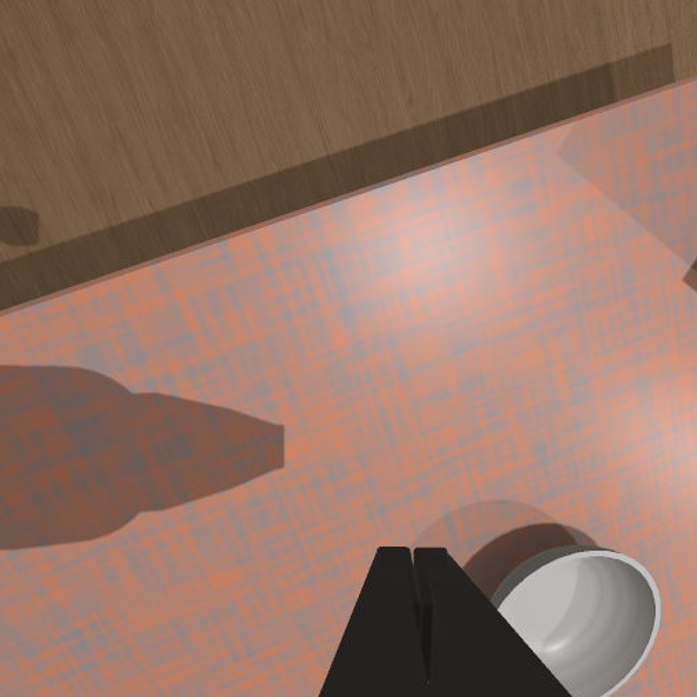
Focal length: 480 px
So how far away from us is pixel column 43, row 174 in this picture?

Estimated at 791 mm.

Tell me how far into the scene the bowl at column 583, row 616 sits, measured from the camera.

That's 252 mm.

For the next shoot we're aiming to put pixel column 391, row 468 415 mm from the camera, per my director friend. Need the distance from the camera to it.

Depth: 219 mm.

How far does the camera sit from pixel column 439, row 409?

Estimated at 216 mm.

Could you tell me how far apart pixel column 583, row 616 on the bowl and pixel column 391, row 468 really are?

I get 145 mm.

